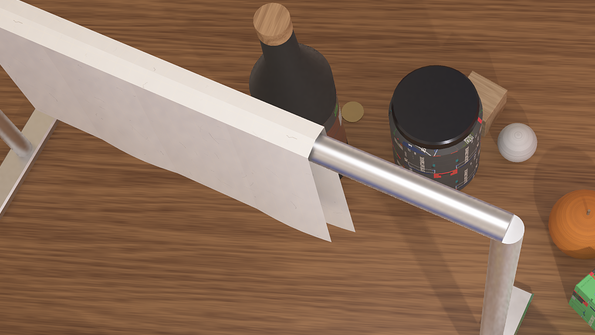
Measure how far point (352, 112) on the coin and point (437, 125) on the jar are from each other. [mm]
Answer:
180 mm
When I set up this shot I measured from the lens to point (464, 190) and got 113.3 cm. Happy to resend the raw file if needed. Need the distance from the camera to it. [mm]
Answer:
1133 mm
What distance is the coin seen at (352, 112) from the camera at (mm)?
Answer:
1178 mm
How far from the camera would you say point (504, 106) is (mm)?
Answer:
1157 mm
